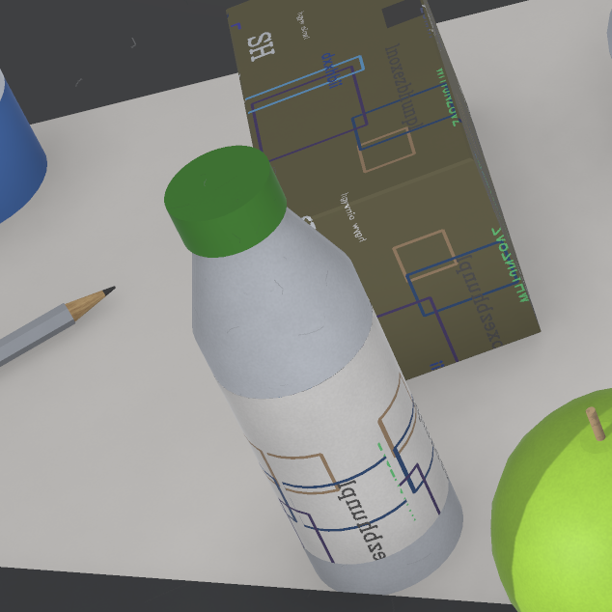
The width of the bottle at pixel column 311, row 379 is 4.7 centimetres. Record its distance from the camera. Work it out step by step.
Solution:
Actual size = 4.7 cm, as given
Endpoints: (229, 406), (384, 334)
Size in pixels = √((384 − 229)² + (406 − 334)²) = 171 px
Focal length ≈ 2450 px
Depth = focal length × actual size / size in pixels = 2450 × 4.7 / 171 = 67.3 cm
